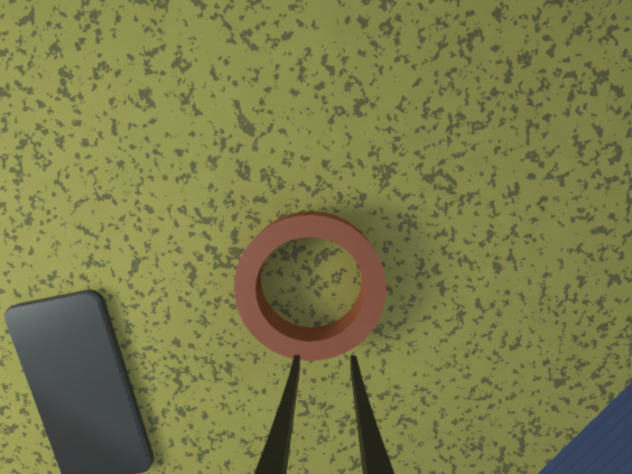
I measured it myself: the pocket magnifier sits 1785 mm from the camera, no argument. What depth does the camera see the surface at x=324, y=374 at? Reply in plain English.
The depth of the surface at x=324, y=374 is 298 mm.
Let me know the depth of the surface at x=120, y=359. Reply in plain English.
The camera sees the surface at x=120, y=359 at a depth of 293 mm.
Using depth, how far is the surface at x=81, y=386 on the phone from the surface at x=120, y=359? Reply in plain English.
Measured point to point, the surface at x=81, y=386 on the phone and the surface at x=120, y=359 are 37 mm apart.
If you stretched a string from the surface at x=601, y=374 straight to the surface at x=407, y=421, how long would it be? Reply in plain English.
The 3D distance between the surface at x=601, y=374 and the surface at x=407, y=421 comes to 157 mm.
